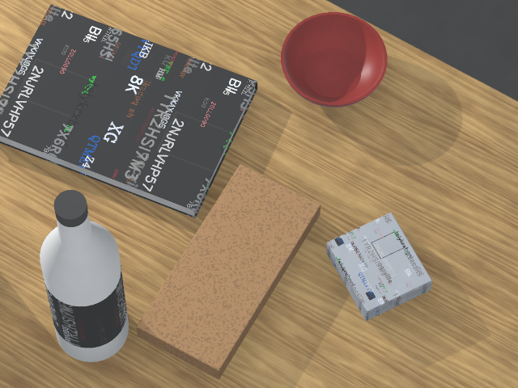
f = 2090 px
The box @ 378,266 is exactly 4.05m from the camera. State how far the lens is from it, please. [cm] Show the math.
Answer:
Distance ≈ 405.0 cm (as stated)
There's nothing to calculate: the depth is 405.0 cm.
